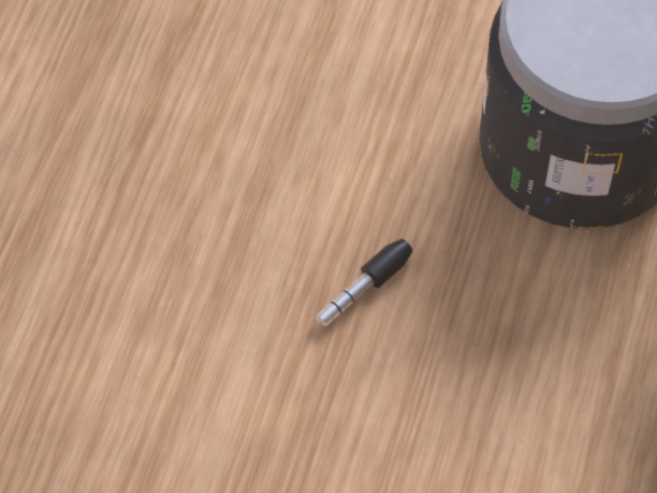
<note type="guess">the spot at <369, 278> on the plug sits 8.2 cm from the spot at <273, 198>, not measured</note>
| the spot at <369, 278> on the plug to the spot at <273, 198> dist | 6.1 cm |
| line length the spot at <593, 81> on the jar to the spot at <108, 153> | 22.8 cm |
